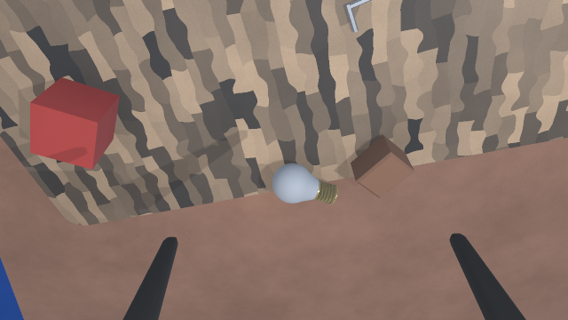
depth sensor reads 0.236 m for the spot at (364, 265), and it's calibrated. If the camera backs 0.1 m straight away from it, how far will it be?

0.336 m

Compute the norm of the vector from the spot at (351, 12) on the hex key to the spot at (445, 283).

0.195 m

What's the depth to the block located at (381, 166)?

0.167 m

